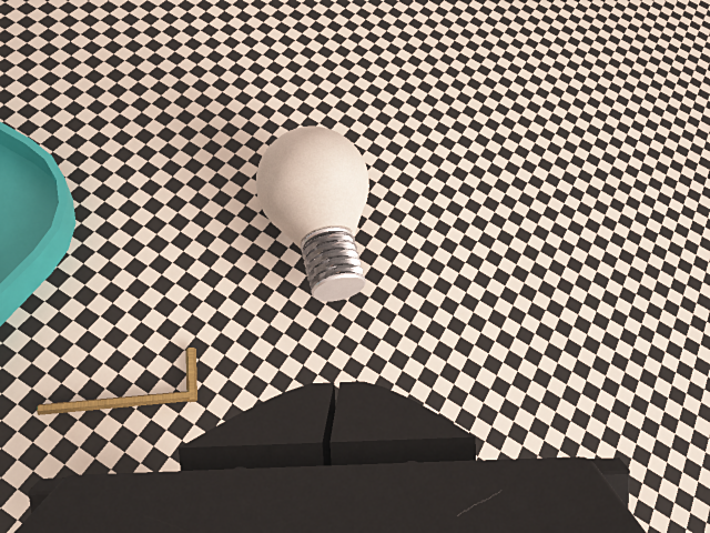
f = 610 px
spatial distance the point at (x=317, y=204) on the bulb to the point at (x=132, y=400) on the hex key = 4.5 inches
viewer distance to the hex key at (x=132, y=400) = 10.1 inches
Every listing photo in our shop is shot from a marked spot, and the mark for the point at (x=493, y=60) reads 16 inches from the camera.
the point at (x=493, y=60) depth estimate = 16 inches
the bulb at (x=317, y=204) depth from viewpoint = 10.7 inches
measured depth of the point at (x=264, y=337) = 11.2 inches
